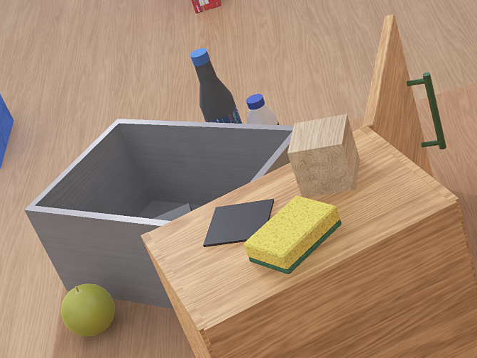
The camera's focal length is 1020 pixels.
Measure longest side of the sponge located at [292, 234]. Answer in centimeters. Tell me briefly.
Roughly 9.6 cm at its longest.
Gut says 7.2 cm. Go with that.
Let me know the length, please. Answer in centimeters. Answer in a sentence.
I'd put the sponge located at [292, 234] at 9.6 cm.
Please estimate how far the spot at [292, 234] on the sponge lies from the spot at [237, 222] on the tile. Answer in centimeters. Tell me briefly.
Close to 10.8 cm.
